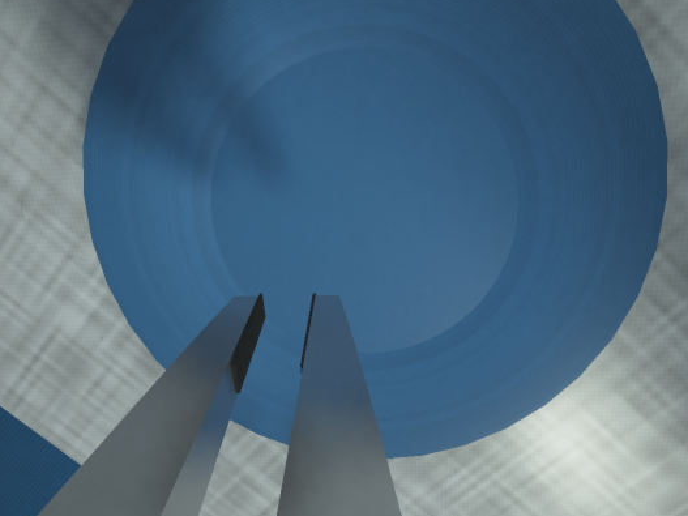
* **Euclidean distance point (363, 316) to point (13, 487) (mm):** 2032
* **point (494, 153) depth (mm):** 136
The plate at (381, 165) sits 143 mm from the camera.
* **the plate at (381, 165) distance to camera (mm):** 143
